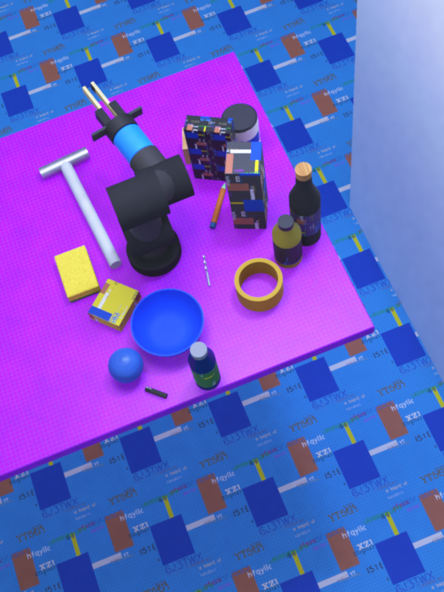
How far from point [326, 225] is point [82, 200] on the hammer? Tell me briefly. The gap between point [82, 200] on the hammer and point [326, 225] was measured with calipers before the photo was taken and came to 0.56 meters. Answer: Based on your figure, 0.56 meters.
